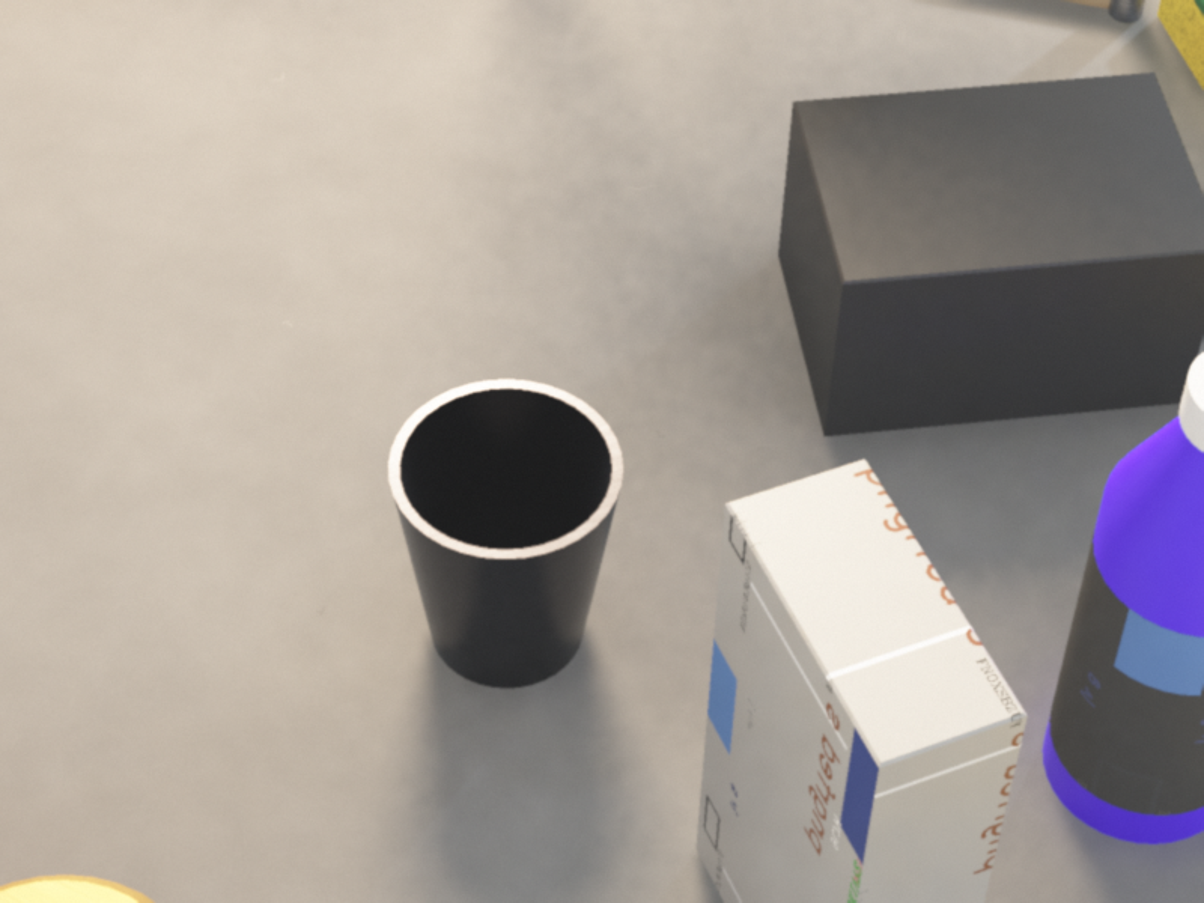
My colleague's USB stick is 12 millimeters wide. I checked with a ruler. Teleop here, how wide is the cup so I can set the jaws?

Looks like 61 millimeters.

